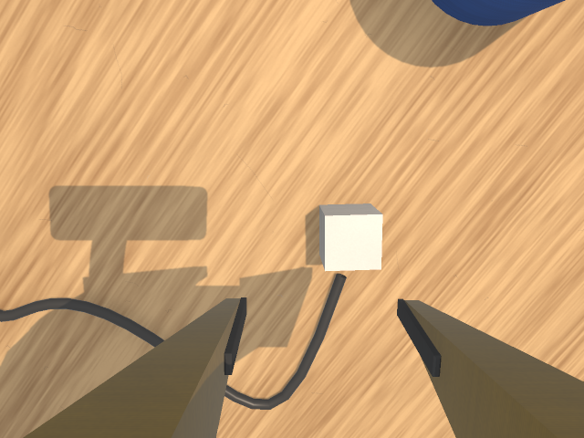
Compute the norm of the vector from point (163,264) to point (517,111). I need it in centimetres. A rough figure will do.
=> Approx. 19 centimeters
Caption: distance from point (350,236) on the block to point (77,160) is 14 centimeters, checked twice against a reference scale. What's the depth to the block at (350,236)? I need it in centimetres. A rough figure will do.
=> Approx. 20 centimeters
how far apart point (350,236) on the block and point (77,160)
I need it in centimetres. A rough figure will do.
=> 14 centimeters
